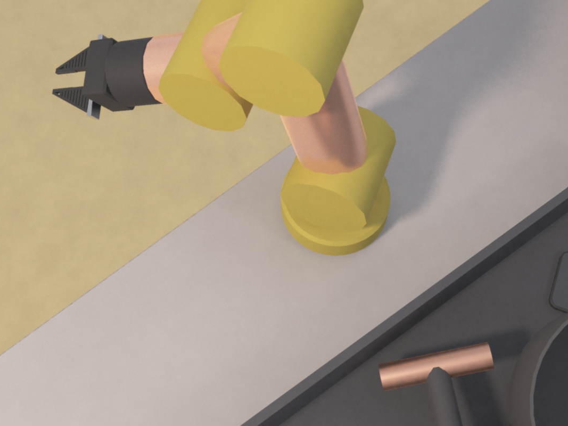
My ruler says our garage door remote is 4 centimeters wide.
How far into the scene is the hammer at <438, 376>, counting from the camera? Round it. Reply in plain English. That's 85 centimeters.
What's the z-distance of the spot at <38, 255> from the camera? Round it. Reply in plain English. 181 centimeters from the camera.
